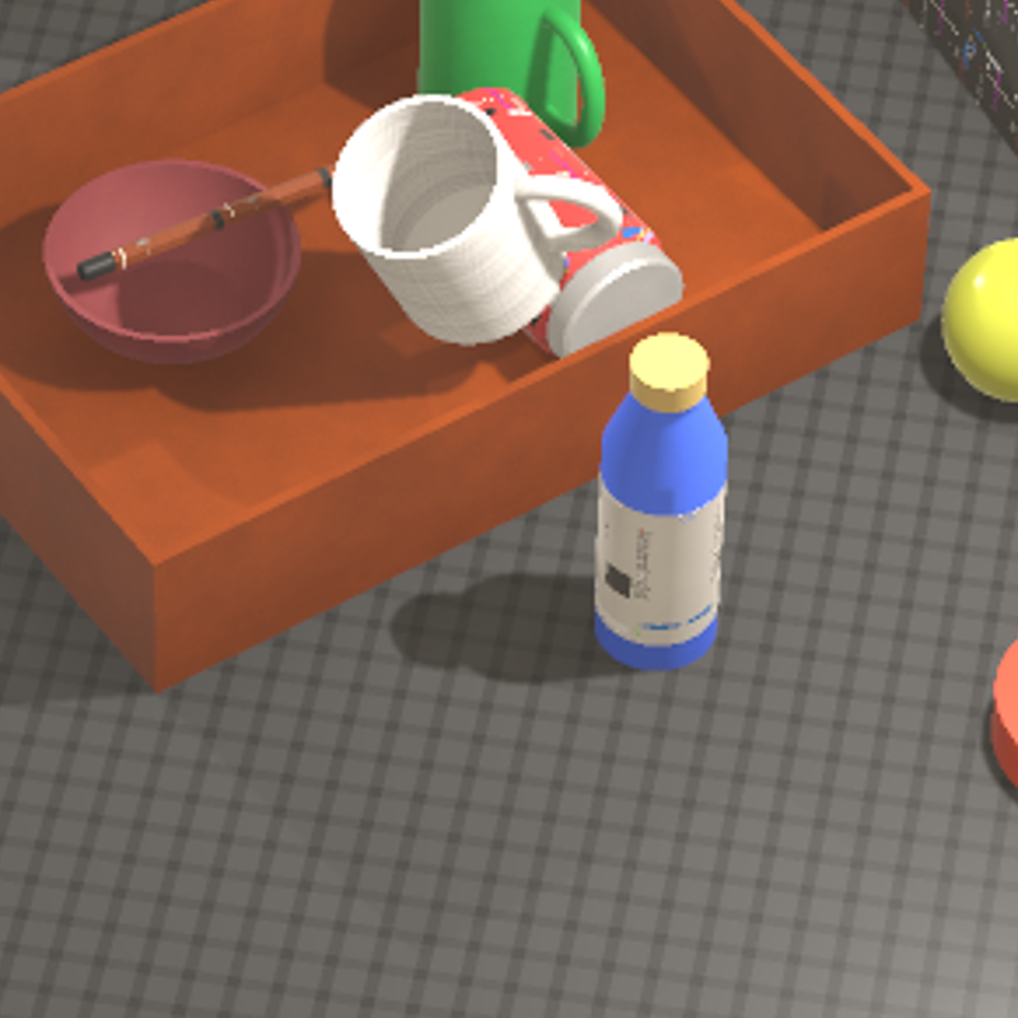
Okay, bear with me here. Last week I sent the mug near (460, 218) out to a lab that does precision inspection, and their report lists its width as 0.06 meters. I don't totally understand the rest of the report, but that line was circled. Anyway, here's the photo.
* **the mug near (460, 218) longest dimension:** 0.09 meters
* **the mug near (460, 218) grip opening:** 0.06 meters
